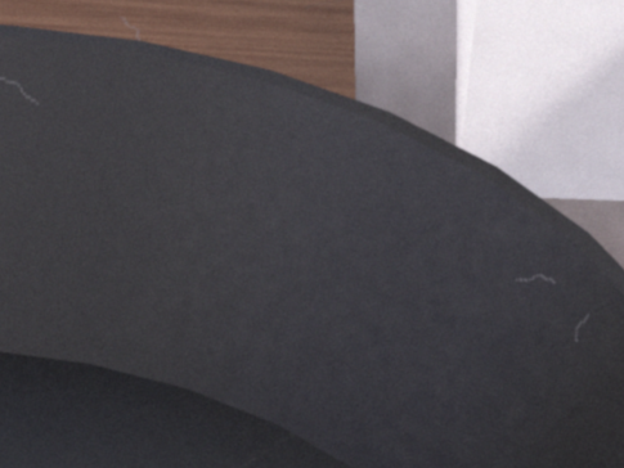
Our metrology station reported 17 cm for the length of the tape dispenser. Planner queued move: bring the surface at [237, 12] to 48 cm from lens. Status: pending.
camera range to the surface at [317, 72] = 71 cm
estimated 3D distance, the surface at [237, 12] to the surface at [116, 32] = 2 cm
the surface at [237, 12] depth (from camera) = 73 cm
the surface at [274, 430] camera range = 62 cm
